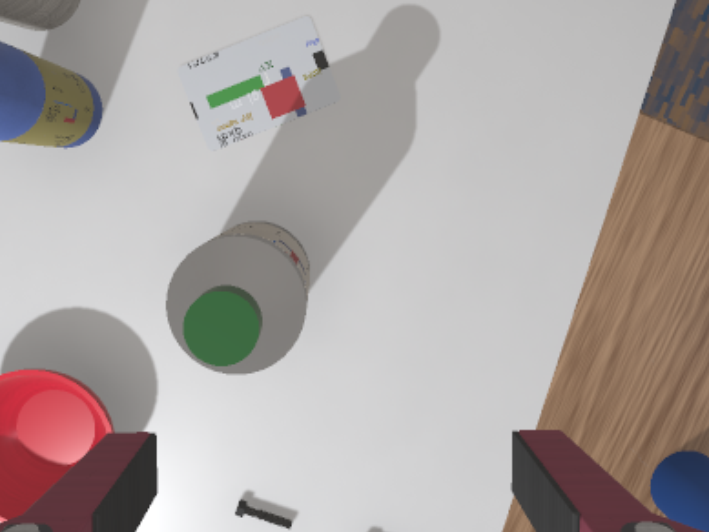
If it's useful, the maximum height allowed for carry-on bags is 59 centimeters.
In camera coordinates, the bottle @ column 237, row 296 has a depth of 24 centimeters.
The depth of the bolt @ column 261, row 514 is 39 centimeters.
